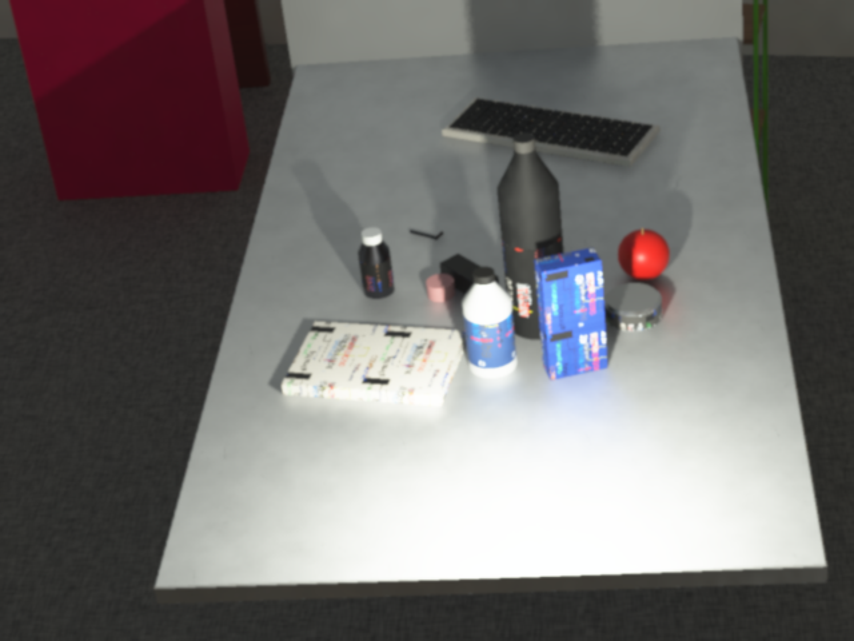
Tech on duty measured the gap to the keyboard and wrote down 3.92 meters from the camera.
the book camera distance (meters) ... 3.27
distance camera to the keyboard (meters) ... 3.92
